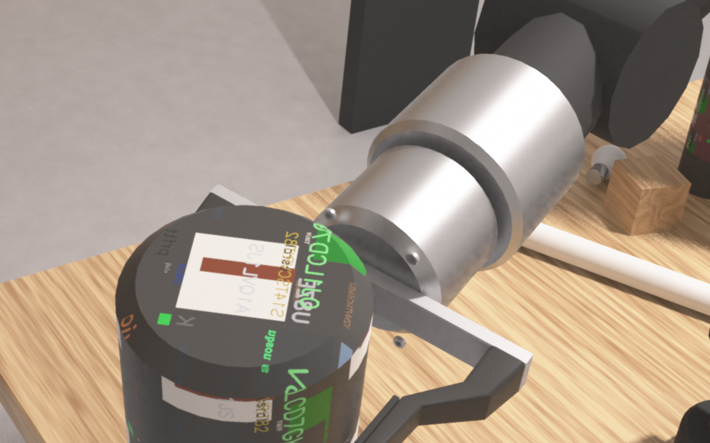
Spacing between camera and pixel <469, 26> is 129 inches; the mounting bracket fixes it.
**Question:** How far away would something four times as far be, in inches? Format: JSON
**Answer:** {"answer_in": 516}

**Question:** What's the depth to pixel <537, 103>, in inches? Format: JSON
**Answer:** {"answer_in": 20}

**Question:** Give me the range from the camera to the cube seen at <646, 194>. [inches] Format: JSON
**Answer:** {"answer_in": 49}

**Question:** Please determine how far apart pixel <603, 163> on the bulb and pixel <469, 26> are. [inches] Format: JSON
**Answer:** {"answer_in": 79}

